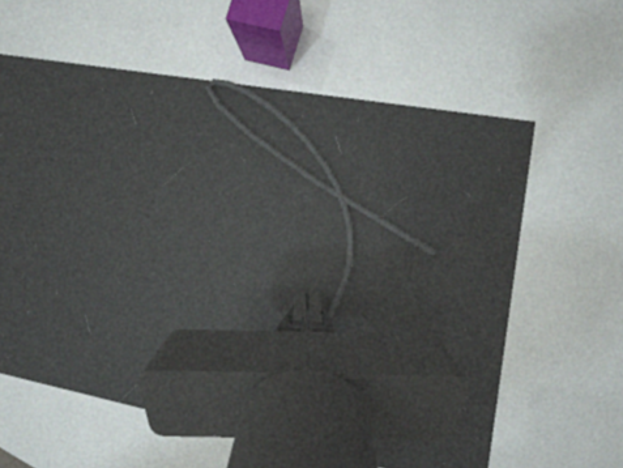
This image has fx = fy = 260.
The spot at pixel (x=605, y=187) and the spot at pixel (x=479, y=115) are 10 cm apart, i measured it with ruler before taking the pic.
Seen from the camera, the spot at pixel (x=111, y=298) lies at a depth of 21 cm.
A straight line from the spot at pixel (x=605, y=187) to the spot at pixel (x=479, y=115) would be 10 cm long.
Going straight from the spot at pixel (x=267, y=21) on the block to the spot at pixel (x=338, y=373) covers 21 cm.
